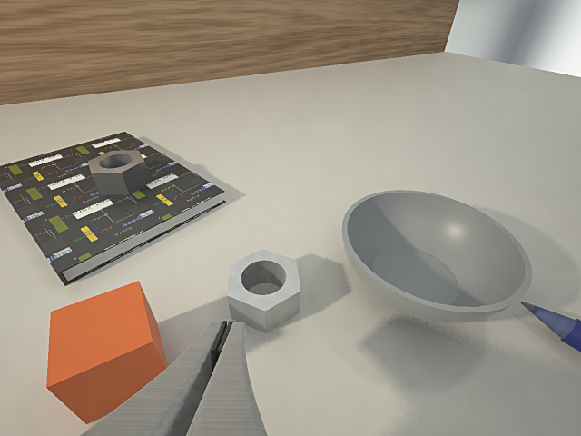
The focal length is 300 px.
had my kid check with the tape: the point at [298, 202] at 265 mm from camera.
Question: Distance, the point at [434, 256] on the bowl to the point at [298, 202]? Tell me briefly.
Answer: 116 mm

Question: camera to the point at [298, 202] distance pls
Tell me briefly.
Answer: Depth: 265 mm.

